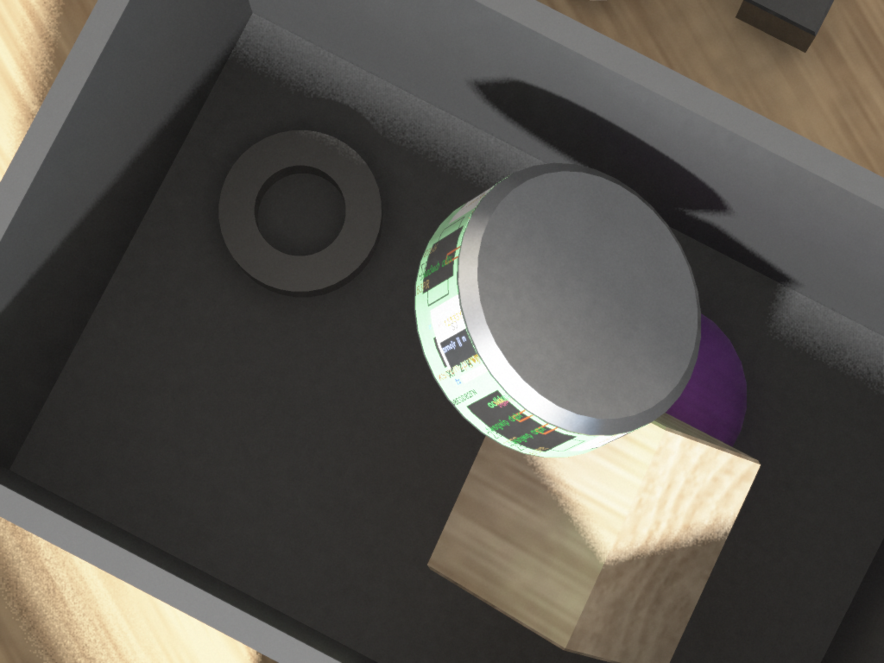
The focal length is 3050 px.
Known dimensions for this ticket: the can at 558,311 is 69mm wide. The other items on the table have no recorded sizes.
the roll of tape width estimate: 45mm.
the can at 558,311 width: 69mm.
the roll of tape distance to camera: 844mm.
